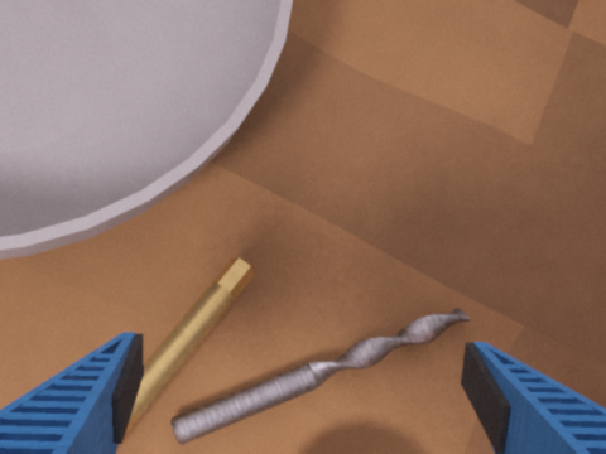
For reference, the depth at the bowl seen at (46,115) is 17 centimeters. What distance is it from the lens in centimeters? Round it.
17 centimeters.
